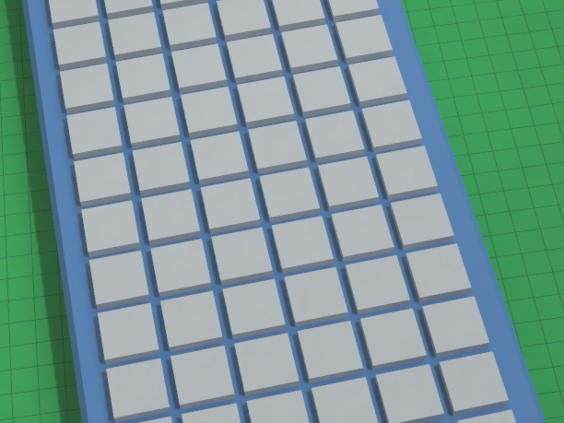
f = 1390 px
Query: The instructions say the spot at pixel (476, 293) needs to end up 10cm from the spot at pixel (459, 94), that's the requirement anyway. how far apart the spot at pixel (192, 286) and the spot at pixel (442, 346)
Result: About 7.7cm, straight-line.
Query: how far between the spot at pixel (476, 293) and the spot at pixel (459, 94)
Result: About 8.8cm, straight-line.
